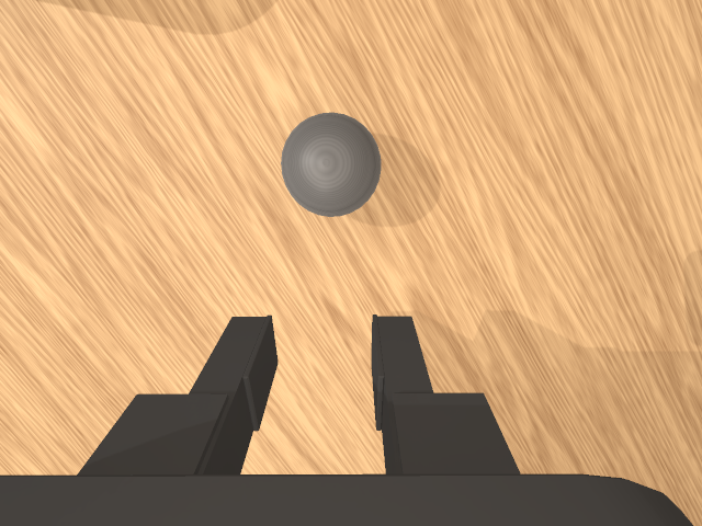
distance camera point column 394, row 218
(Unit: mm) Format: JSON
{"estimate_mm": 154}

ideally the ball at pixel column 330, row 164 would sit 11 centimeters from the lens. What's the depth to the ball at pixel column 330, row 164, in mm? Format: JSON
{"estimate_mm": 111}

